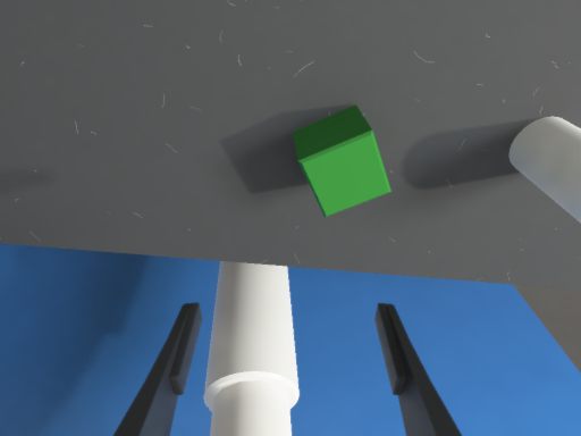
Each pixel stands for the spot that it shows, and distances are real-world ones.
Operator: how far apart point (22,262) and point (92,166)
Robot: 578 millimetres.
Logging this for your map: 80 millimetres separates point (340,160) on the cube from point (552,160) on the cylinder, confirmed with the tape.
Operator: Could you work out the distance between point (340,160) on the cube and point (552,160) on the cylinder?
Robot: 80 millimetres.
